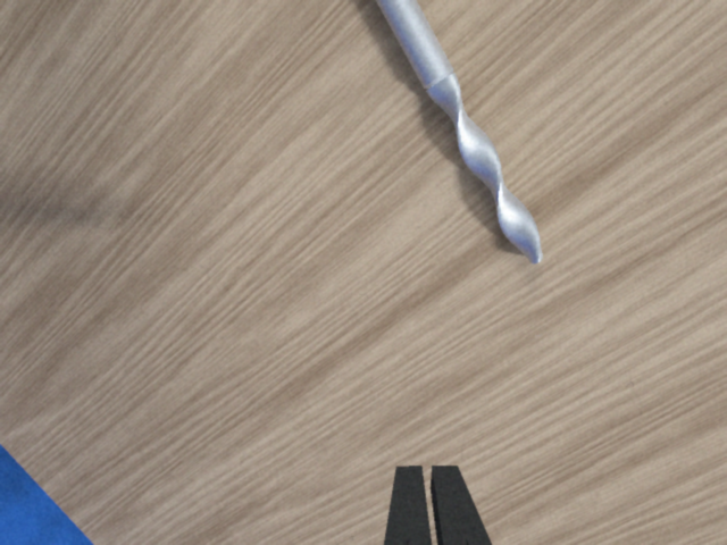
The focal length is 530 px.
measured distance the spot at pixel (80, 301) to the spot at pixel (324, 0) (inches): 6
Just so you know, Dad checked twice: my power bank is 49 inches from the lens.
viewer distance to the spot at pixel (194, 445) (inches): 9
